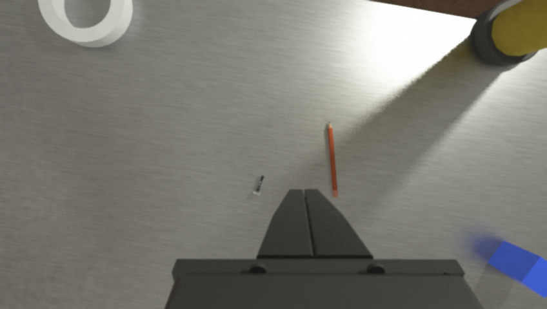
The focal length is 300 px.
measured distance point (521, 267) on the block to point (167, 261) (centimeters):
49.6
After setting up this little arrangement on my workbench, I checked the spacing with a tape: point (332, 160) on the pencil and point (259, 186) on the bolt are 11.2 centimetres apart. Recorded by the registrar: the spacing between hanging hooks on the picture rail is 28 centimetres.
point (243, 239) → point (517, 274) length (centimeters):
38.1
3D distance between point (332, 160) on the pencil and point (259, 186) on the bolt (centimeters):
11.2
